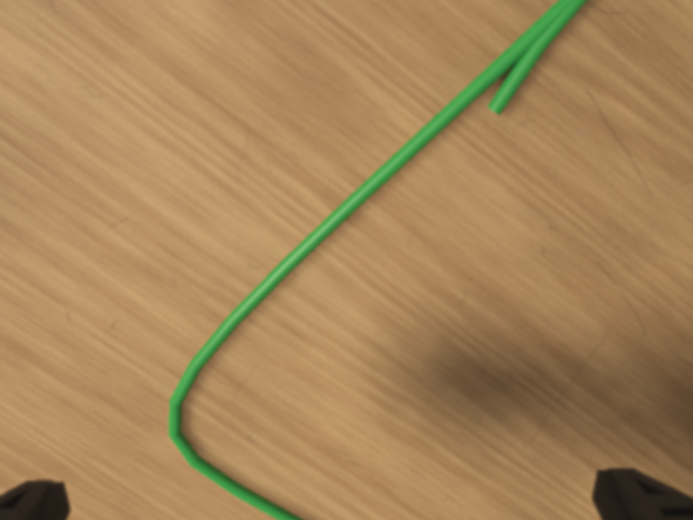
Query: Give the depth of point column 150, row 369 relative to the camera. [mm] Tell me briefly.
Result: The distance between the lens and point column 150, row 369 is 198 millimetres.
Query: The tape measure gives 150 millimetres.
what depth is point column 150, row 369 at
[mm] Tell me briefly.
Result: In camera coordinates, point column 150, row 369 has a depth of 150 millimetres.
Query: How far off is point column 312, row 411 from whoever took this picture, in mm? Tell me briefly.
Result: Point column 312, row 411 is at a depth of 150 millimetres.
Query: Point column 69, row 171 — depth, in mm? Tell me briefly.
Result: Along the camera's viewing axis, point column 69, row 171 is 139 millimetres out.
